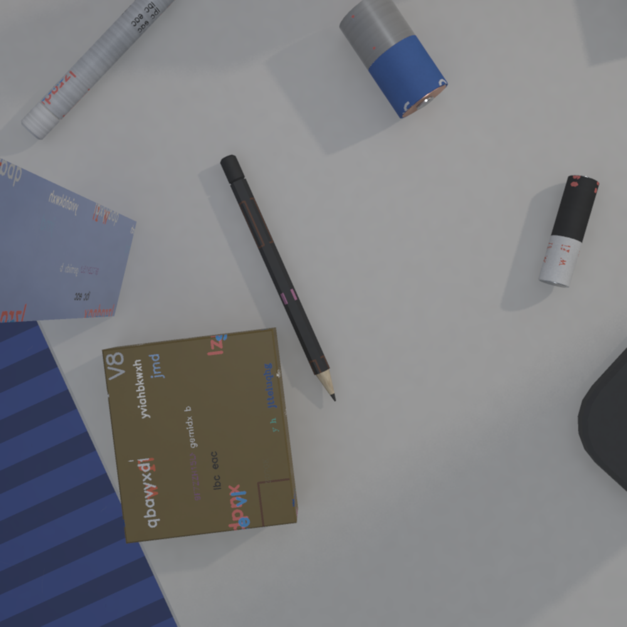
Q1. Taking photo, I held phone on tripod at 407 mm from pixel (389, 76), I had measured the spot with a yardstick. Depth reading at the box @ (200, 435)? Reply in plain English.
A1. It's 404 mm away.

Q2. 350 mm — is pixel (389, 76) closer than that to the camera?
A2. No.

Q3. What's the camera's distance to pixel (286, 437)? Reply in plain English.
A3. 405 mm from the camera.

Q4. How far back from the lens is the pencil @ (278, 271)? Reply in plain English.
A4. Depth: 426 mm.

